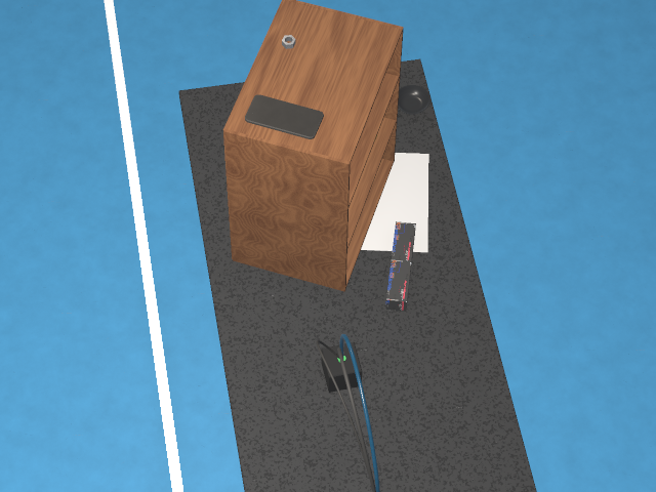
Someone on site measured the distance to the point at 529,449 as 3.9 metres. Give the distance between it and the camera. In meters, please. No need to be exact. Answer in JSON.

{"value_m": 3.9}

